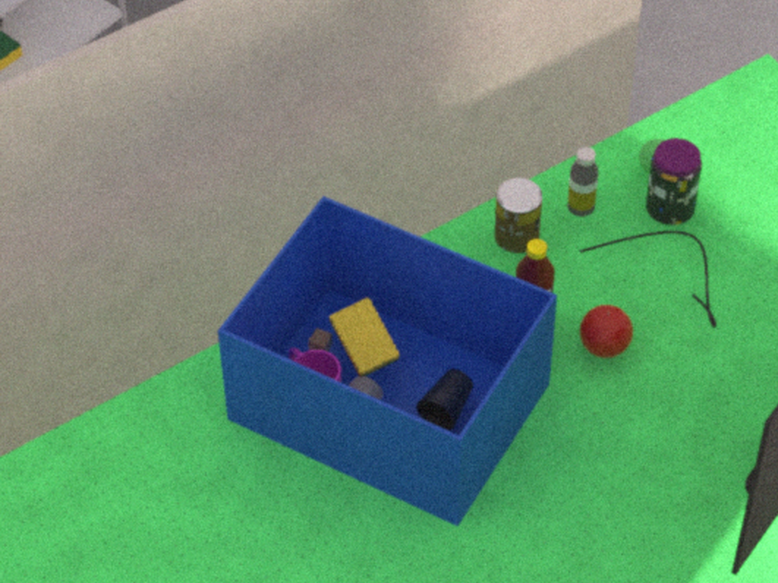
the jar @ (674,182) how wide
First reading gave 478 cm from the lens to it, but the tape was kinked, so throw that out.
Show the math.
Distance ≈ 345.0 cm
Edge pixels: (650, 178), (698, 185)
Span in pixels = √((698 − 650)² + (185 − 178)²) = 49 px
Focal length ≈ 2130 px
Real span = distance × span in pixels ÷ focal length = 345.0 × 49 ÷ 2130 = 7.9 cm
